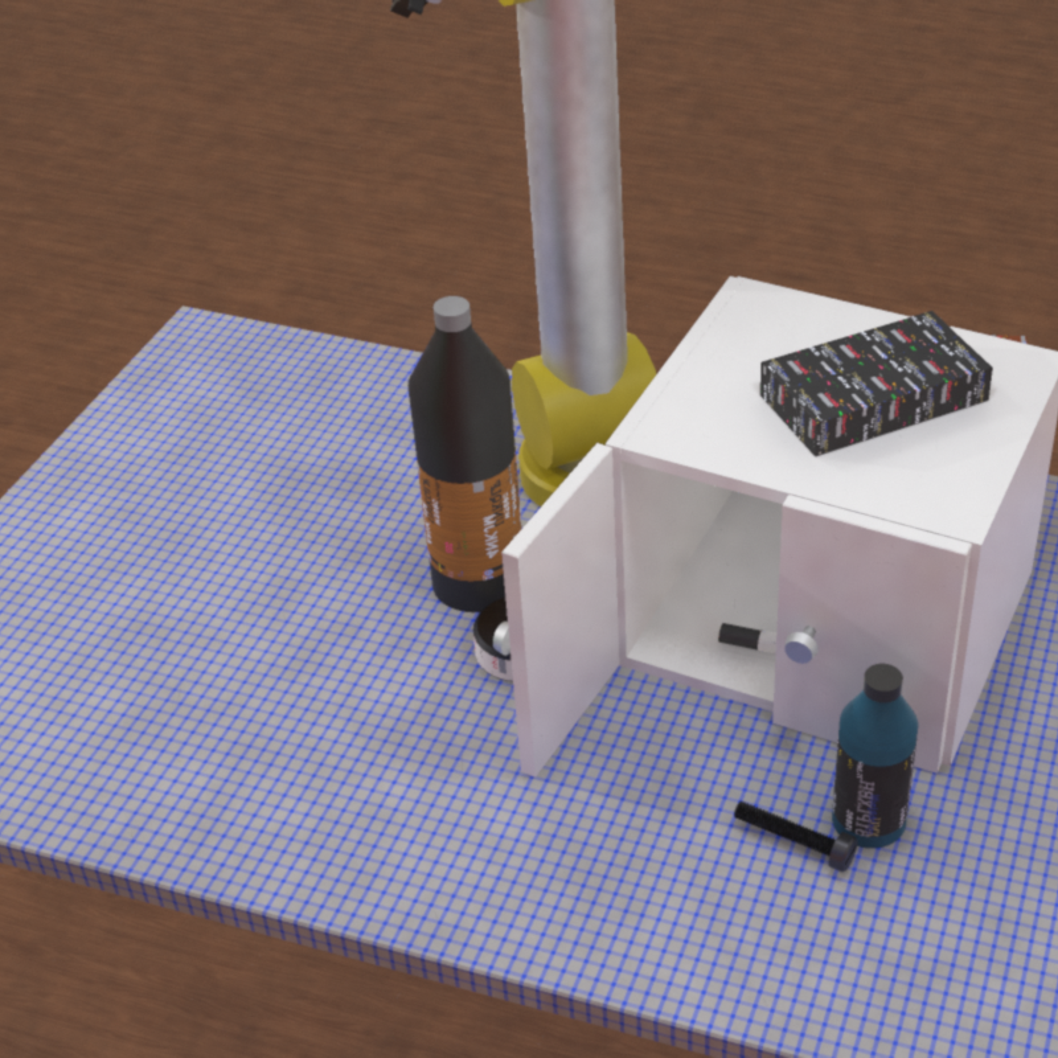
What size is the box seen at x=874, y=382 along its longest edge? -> 0.18 meters
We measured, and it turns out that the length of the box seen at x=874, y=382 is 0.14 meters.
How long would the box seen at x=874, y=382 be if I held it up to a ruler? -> 0.14 meters
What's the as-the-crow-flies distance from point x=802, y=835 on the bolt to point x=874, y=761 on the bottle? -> 0.08 meters
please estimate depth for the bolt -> 1.17 meters
